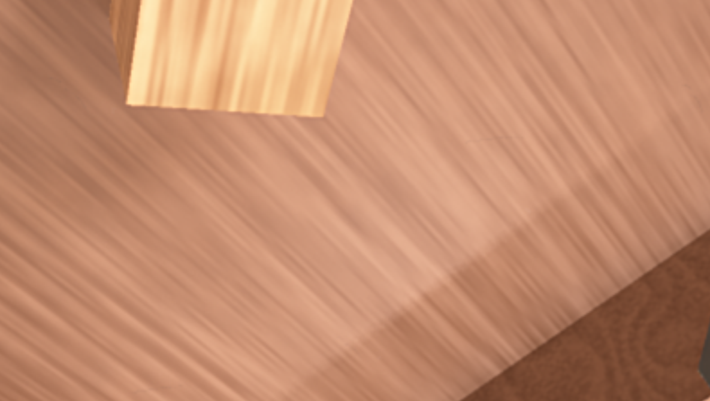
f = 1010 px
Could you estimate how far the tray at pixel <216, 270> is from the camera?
8 inches.
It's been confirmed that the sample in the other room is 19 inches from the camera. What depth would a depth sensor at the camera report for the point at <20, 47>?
6 inches.
